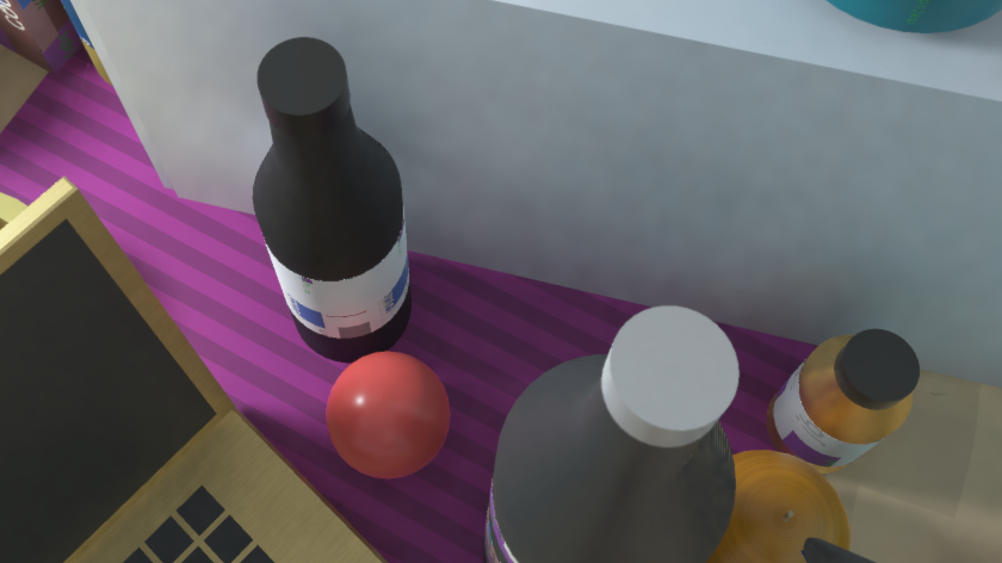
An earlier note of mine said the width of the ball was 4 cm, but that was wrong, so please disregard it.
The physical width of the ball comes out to 5 cm.
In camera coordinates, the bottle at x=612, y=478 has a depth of 33 cm.
